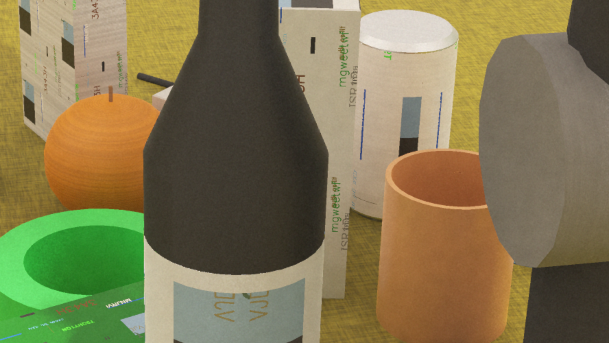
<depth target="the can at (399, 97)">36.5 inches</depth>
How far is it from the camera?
36.5 inches
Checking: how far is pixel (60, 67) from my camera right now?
around 39.6 inches
